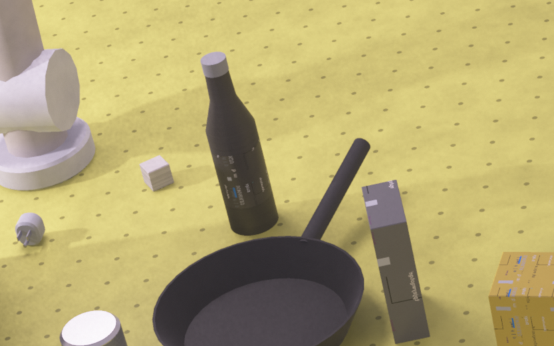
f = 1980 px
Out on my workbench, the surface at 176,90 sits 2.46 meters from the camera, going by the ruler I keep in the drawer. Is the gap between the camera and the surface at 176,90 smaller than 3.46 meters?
Yes.
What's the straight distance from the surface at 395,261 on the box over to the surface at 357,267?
~0.11 meters.
